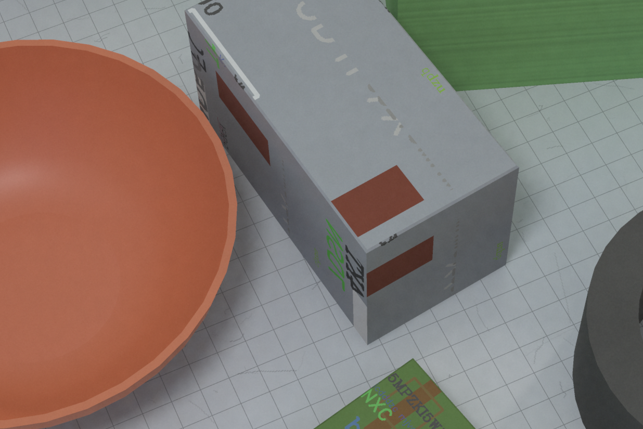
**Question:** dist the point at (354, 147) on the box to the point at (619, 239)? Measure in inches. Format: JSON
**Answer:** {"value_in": 4}

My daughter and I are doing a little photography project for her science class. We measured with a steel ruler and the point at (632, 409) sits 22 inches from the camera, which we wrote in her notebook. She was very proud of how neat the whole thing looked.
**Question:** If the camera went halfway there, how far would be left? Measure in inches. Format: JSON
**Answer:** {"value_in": 11}

